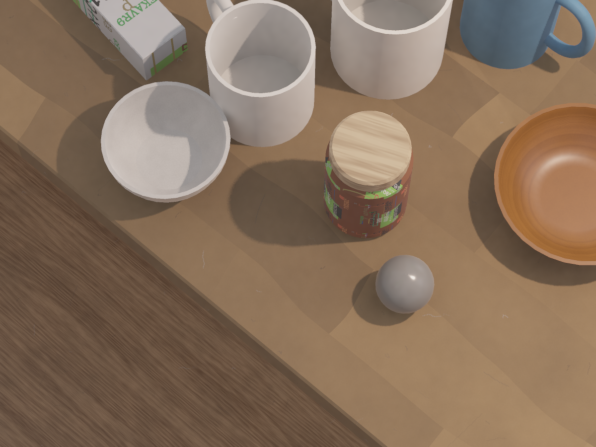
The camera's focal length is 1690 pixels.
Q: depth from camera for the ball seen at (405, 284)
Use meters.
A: 1.21 m
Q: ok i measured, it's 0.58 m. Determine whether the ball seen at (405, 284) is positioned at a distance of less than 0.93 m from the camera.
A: Yep
